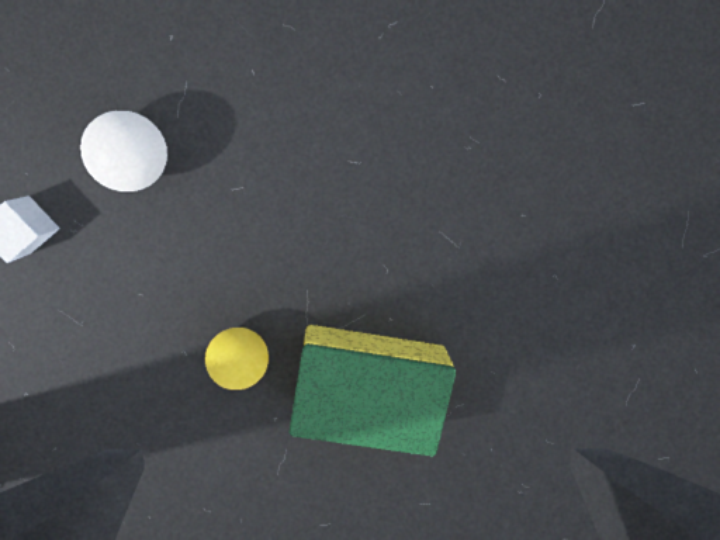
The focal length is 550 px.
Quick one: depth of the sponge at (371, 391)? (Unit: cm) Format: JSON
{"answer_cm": 34.5}
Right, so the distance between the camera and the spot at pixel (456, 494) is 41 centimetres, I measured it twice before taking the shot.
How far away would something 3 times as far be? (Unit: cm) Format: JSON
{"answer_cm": 123}
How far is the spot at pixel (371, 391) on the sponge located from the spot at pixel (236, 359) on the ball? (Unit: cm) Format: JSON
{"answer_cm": 8.5}
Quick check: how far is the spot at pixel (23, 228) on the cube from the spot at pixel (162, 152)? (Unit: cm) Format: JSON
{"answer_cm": 9.5}
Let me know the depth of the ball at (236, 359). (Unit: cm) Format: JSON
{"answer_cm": 33.7}
